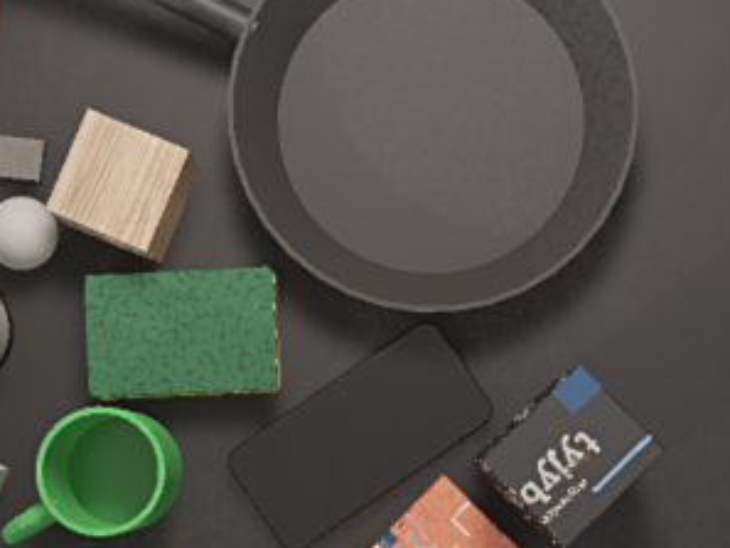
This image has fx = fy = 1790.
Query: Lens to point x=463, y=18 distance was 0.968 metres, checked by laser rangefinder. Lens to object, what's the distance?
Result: 0.968 metres.
